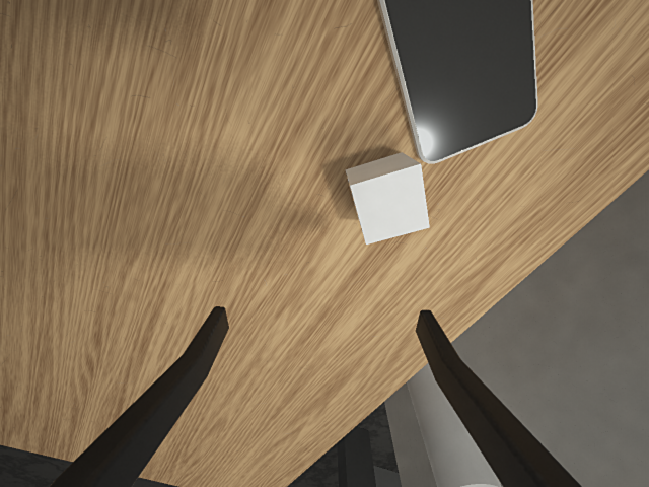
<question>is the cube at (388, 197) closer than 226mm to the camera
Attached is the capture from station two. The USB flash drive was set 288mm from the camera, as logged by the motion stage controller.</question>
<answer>yes</answer>
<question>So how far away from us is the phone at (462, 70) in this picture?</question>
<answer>~151mm</answer>
